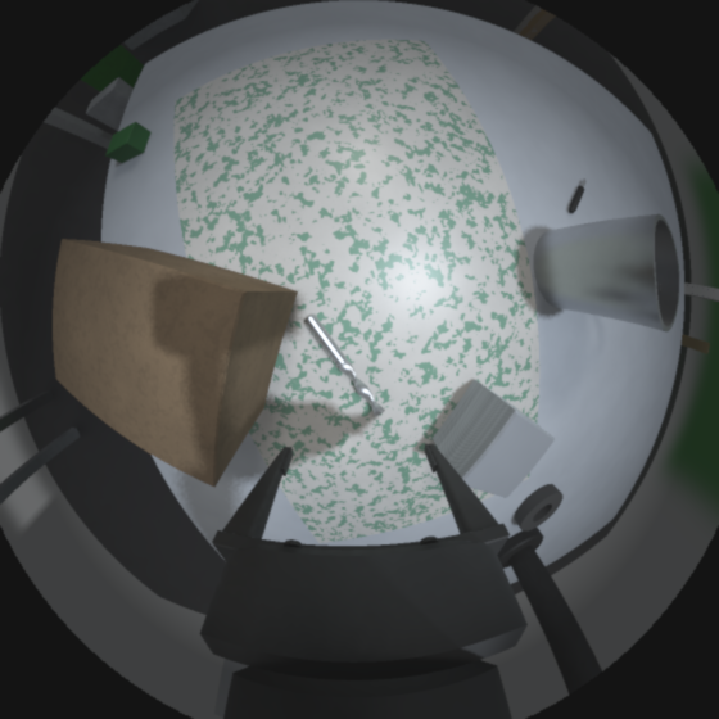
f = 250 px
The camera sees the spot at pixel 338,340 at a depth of 15.5 cm.
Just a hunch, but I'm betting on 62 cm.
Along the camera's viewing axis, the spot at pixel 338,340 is 15.5 cm out.
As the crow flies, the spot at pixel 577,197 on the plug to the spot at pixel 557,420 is 21.9 cm.
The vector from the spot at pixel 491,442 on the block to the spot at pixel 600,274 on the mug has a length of 12.1 cm.
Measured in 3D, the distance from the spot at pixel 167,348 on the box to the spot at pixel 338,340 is 10.3 cm.
